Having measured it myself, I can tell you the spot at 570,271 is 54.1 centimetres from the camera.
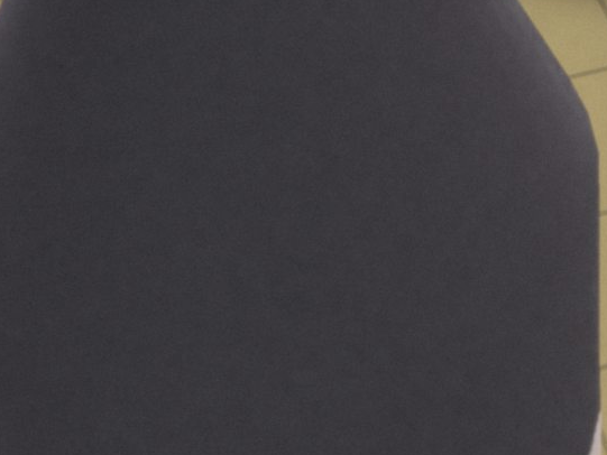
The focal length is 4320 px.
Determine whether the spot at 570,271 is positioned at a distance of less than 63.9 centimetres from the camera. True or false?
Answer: true
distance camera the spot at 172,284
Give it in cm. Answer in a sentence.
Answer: The depth is 52 centimetres.
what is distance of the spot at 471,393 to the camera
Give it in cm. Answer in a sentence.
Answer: It's 53.4 centimetres away.
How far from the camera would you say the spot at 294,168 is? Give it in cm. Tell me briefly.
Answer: 51.4 centimetres from the camera.
